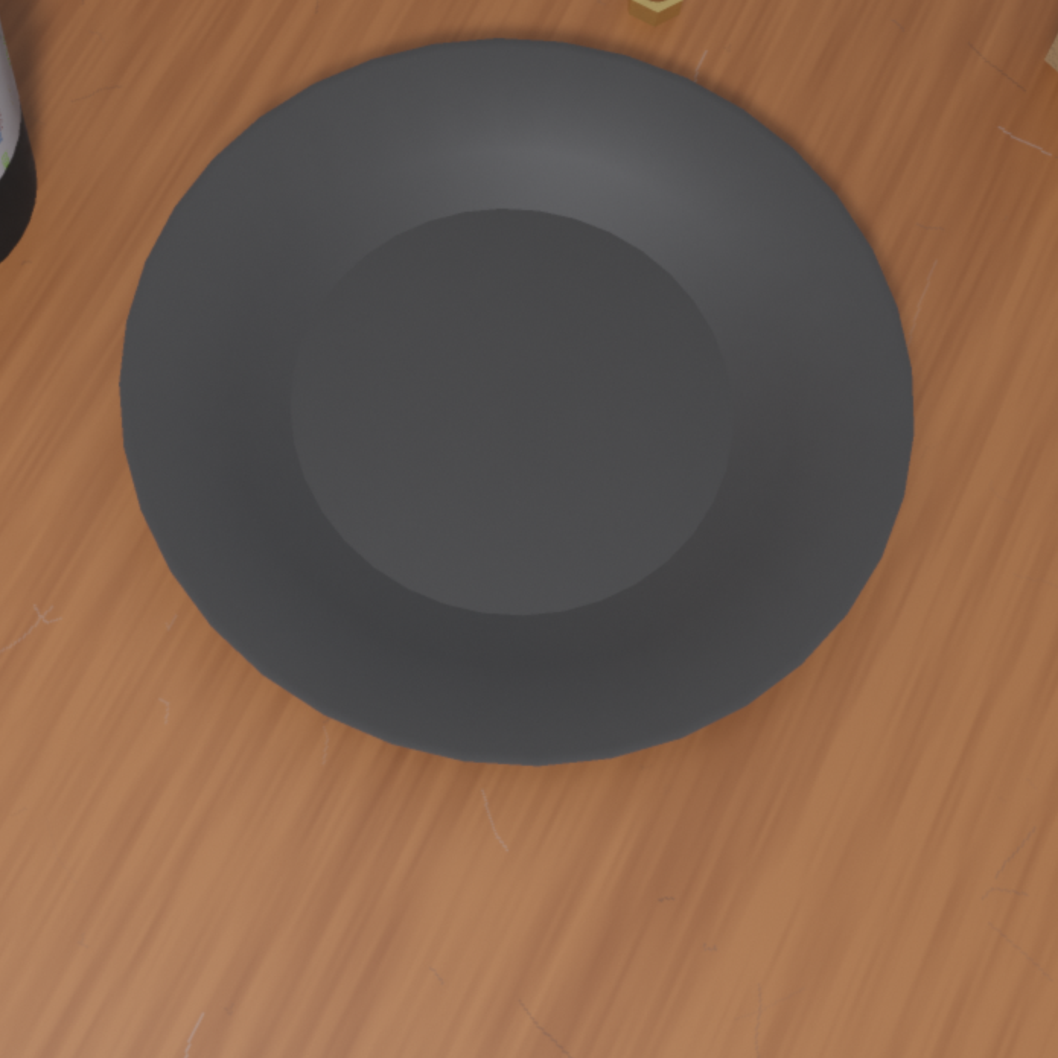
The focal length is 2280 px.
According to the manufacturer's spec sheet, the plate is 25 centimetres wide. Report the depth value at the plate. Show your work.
True size = 25.0 cm (given)
Endpoints: (124, 432), (910, 371)
Size in pixels = sqrt((910 - 124)^2 + (432 - 371)^2) = 788 px
Depth = focal length * true size / size in pixels = 2280 * 25.0 / 788 = 72.3 cm
